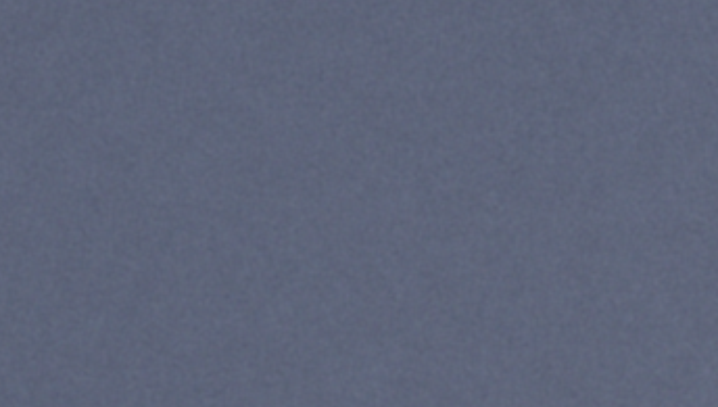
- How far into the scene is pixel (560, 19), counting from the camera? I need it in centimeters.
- 468 cm
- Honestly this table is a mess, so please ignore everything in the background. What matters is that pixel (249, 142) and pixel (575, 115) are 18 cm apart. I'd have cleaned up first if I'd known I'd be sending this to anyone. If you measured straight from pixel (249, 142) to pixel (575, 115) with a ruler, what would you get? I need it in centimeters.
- 18 cm
